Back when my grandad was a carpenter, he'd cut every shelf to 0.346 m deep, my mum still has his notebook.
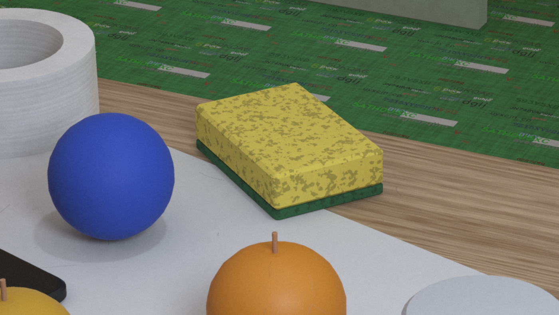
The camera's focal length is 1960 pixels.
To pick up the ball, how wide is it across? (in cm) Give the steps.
Depth ~ 101.9 cm
Edges: (54, 149), (168, 203)
Apparent size = sqrt((168 - 54)**2 + (203 - 149)**2) = 126 px
Real size = depth * apparent size / focal length = 101.9 * 126 / 1960 = 6.6 cm
